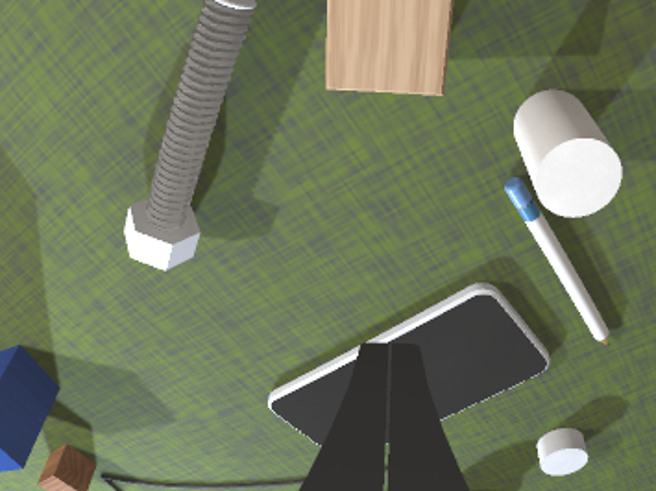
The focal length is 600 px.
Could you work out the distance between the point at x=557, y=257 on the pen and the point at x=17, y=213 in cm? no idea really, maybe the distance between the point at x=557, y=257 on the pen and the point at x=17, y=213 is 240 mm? About 28.1 centimetres
